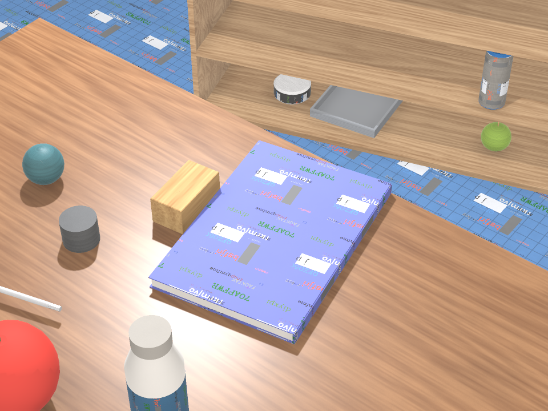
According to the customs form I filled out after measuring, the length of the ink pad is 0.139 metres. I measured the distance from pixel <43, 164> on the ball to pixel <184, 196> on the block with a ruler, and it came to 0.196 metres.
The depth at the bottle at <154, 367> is 1.056 metres.
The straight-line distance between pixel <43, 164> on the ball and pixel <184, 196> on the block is 0.196 metres.
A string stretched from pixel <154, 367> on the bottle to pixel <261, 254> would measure 0.308 metres.
